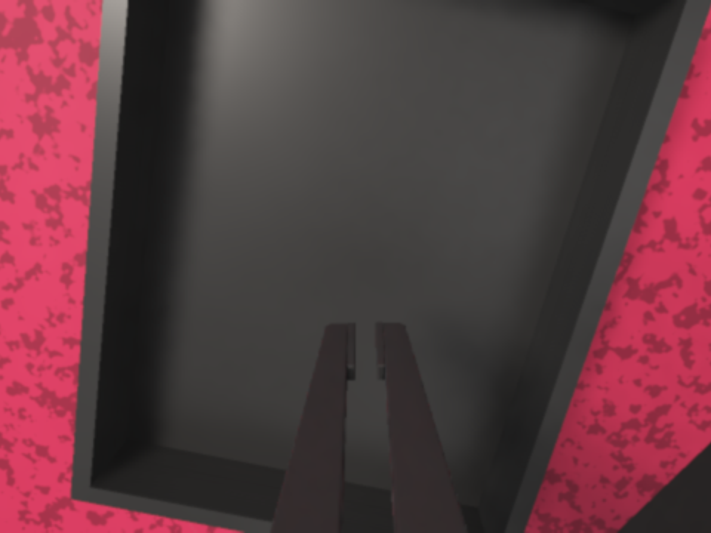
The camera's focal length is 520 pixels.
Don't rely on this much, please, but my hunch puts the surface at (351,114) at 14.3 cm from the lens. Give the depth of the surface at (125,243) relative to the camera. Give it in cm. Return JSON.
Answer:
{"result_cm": 19}
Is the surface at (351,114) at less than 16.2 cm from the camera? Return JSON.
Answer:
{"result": false}
